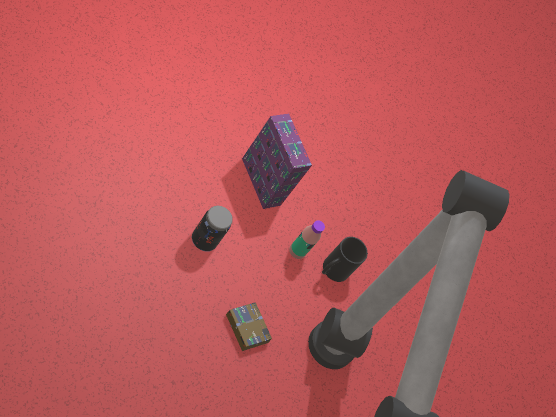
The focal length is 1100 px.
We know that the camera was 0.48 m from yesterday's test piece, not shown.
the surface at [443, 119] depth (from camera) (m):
3.24
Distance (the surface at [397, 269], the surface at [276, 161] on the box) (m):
0.51
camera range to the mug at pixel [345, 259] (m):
2.73
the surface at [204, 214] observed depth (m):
2.77
